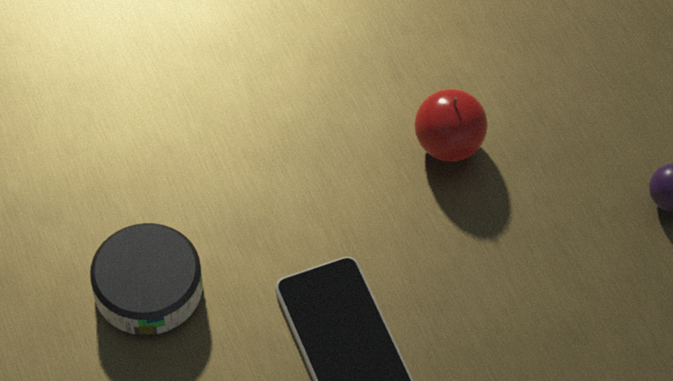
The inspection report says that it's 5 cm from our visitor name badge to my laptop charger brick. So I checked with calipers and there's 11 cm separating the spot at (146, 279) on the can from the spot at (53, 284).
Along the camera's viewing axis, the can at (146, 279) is 140 cm out.
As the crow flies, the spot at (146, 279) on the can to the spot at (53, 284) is 11 cm.
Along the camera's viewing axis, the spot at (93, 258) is 142 cm out.
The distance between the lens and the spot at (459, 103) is 150 cm.
